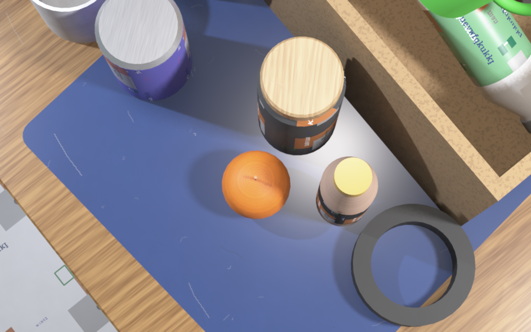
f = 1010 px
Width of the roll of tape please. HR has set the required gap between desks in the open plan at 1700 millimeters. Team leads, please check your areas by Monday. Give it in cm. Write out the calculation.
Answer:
Distance from the camera ≈ 88.6 cm
Edge pixels: (363, 228), (462, 303)
Size in pixels = √((462 - 363)² + (303 - 228)²) = 124 px
Actual size = distance from the camera · size in pixels / focal length = 88.6 · 124 / 1010 = 10.9 cm
